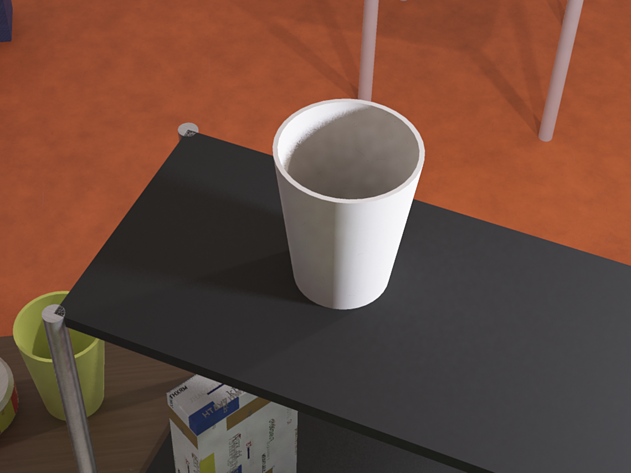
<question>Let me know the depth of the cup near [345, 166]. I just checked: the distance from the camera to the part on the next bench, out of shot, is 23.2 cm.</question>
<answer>75.3 cm or so.</answer>
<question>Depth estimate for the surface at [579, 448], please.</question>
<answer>That's 68.8 cm.</answer>
